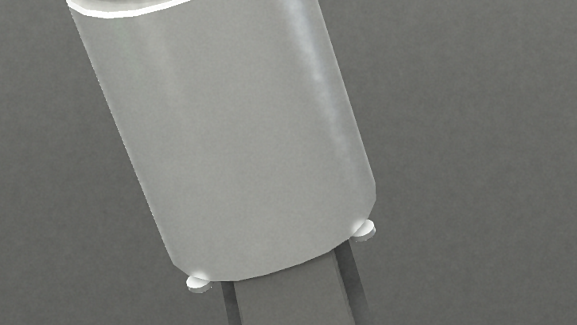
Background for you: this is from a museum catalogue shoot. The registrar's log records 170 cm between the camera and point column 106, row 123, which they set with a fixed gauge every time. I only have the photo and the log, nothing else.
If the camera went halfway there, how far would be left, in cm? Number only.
85
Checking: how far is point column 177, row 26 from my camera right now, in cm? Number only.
39.7
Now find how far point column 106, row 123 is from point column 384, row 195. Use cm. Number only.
30.8
